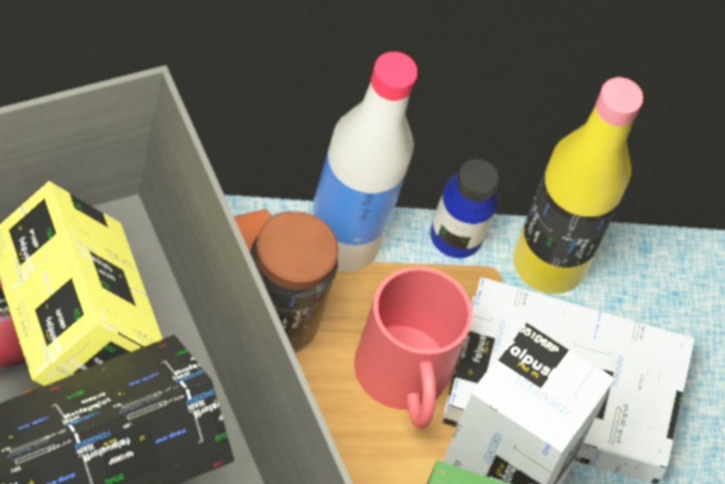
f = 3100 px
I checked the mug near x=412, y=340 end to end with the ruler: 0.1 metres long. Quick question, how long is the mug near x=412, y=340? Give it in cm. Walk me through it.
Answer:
Physical size = 10.0 cm (from the question)
So the length is 10.0 cm.
